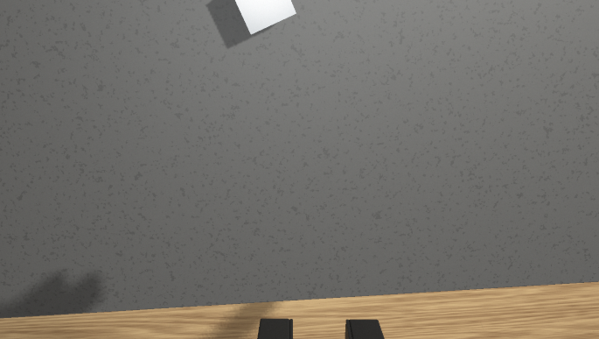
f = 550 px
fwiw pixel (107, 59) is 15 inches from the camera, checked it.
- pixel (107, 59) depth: 15 inches
